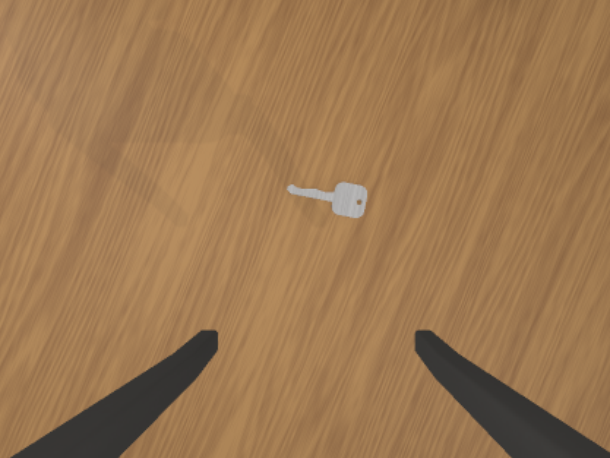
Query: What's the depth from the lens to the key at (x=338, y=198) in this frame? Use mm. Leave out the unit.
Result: 215
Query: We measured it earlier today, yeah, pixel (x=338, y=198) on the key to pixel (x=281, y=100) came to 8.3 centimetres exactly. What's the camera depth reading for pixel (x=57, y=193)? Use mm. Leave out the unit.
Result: 228
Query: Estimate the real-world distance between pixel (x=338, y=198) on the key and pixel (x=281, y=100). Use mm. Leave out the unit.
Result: 83
